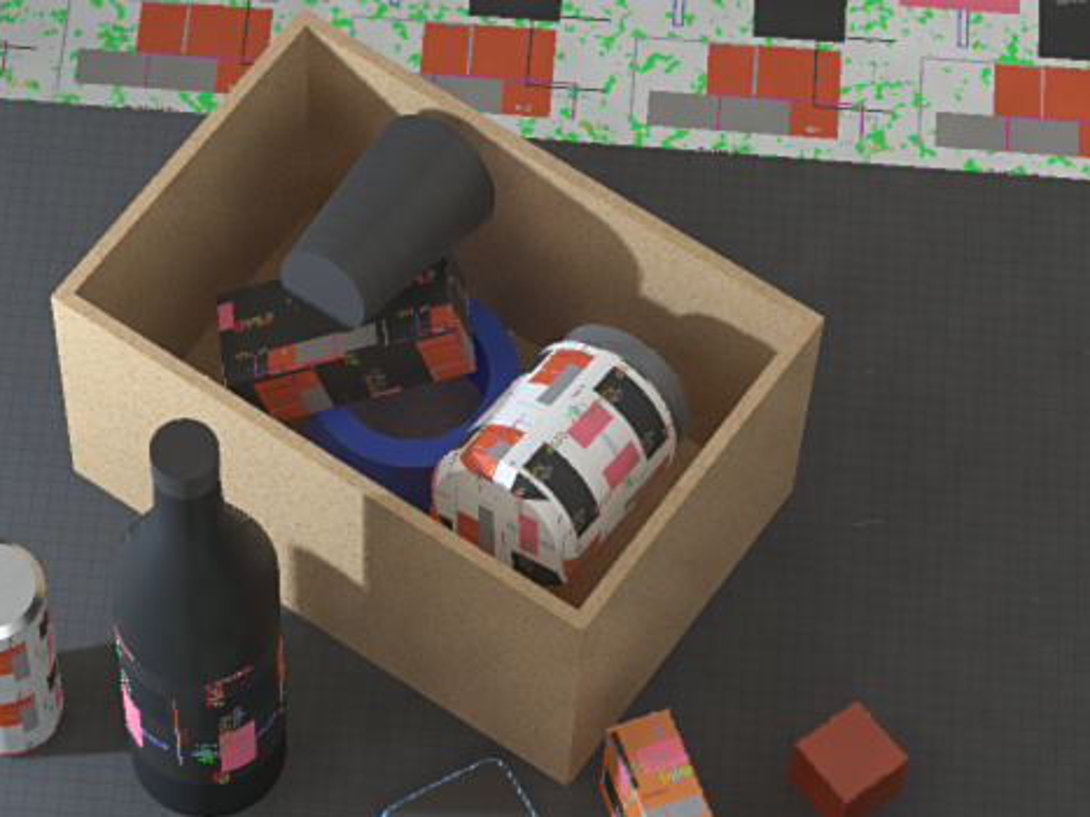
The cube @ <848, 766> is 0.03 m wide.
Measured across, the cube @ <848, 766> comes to 0.03 m.
